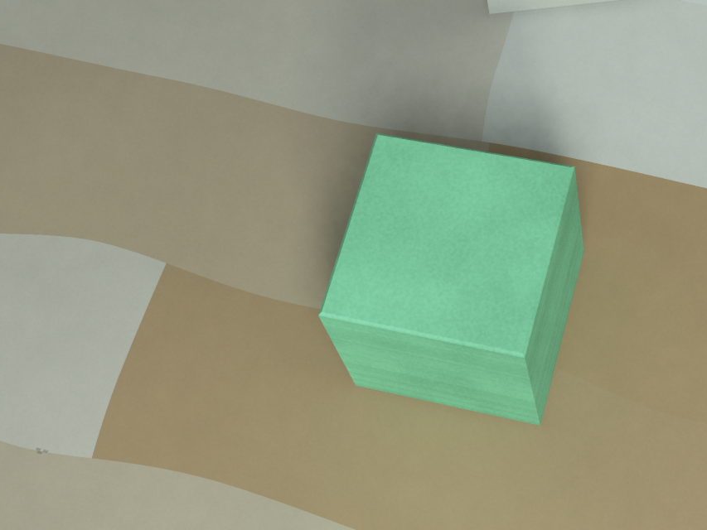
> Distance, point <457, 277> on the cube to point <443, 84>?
9.2 cm
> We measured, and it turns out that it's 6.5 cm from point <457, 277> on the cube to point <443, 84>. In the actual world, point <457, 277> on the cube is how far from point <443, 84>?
6.5 cm
